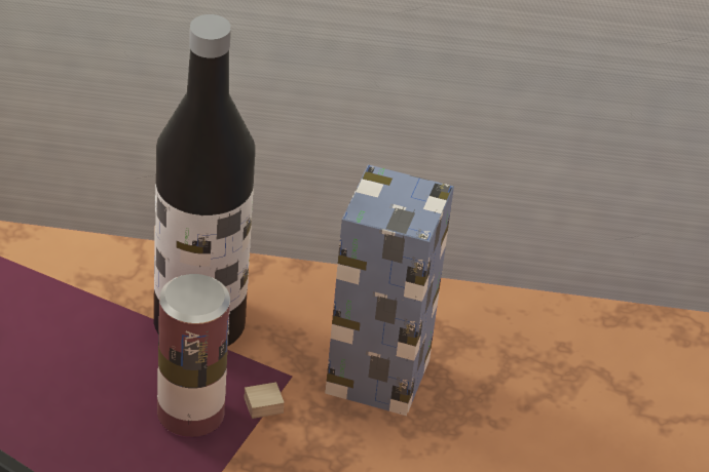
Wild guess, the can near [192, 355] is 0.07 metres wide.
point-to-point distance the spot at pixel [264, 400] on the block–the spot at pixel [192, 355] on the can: 0.11 metres
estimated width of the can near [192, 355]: 0.05 metres
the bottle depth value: 1.72 metres
